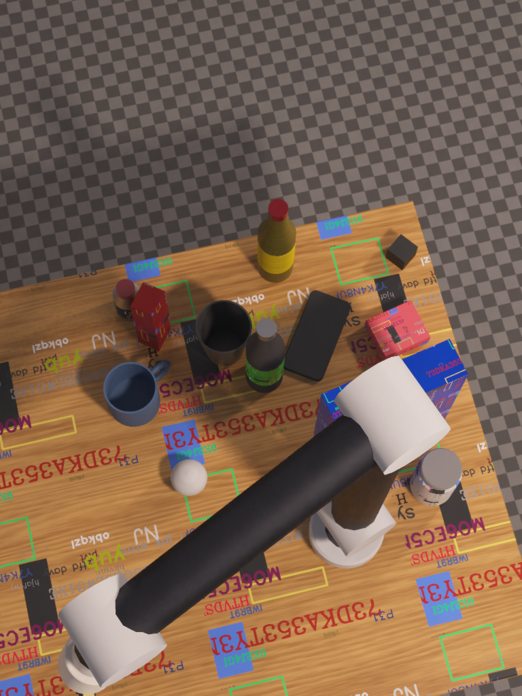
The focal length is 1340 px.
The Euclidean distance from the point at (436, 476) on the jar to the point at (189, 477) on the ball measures 0.4 m.
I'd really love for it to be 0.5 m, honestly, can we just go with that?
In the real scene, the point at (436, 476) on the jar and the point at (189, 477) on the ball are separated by 0.4 m, point to point.
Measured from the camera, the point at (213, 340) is 2.2 m away.
